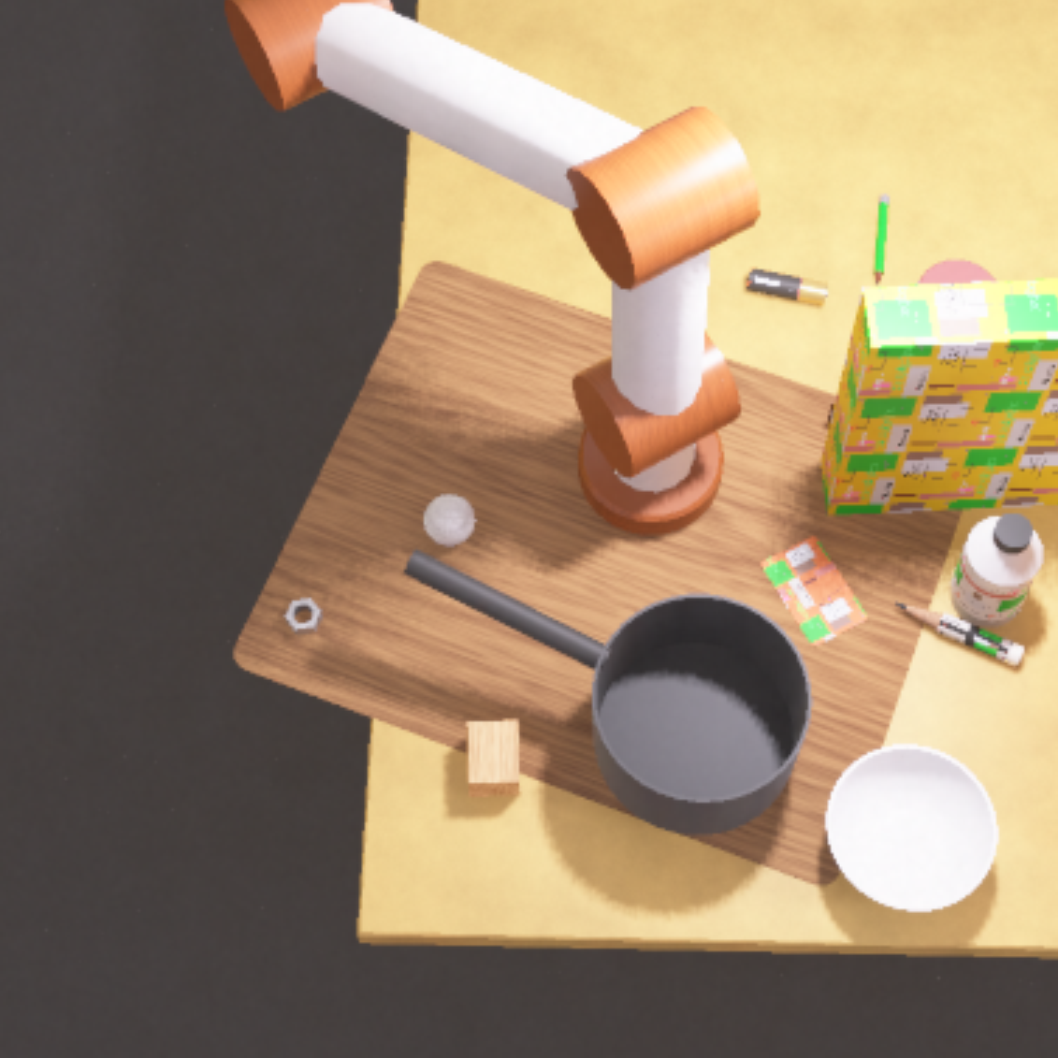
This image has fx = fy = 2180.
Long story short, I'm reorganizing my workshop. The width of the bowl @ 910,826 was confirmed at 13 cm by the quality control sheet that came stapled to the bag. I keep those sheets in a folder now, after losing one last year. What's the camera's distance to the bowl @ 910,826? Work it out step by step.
Actual size: about 13.0 cm (your figure)
Edges: (851, 767), (972, 888)
Apparent size = sqrt((972 - 851)^2 + (888 - 767)^2) = 171 px
Distance from the camera = focal length * actual size / apparent size = 2180 * 13.0 / 171 = 165.7 cm
